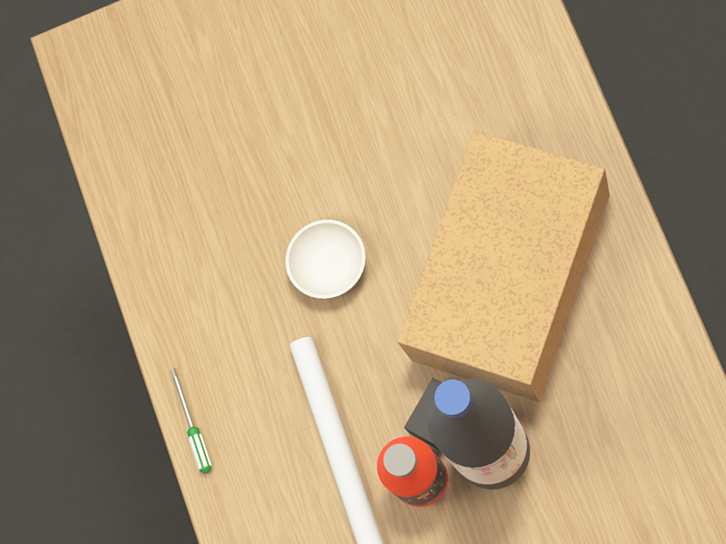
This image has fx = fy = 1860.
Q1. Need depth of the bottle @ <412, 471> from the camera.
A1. Its depth is about 1.73 m.

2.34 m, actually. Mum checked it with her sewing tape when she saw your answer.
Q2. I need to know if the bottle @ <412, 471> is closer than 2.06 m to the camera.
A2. no

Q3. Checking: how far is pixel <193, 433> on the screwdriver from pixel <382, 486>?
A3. Straight line: 0.27 m.

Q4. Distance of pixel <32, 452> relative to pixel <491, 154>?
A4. Straight line: 1.73 m.

